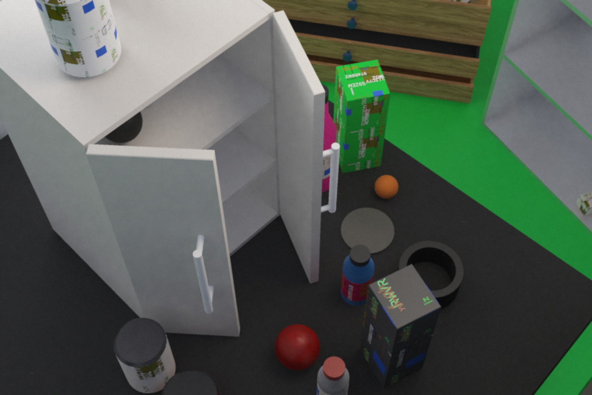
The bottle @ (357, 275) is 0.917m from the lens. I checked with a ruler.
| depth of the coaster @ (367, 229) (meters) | 1.024 |
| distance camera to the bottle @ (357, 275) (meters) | 0.917 |
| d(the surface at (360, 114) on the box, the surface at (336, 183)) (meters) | 0.145 |
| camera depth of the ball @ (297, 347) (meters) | 0.896 |
